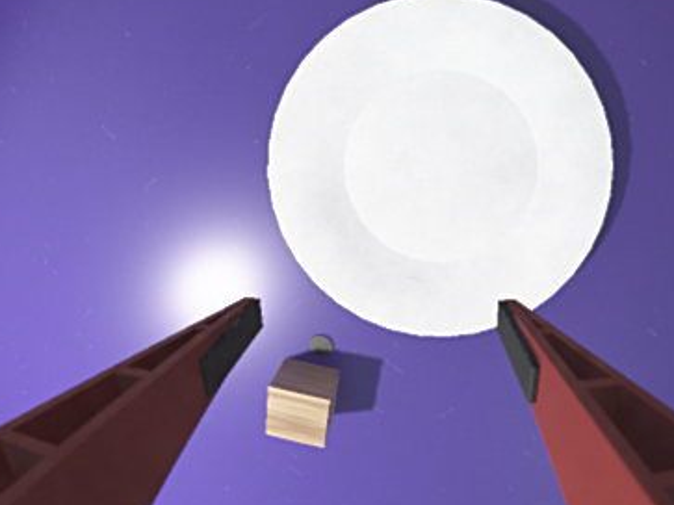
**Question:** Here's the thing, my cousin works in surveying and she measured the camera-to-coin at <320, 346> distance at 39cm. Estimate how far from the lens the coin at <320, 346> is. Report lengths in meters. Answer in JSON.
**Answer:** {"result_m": 0.39}

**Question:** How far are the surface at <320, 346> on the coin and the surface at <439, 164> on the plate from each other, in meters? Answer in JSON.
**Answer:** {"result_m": 0.182}

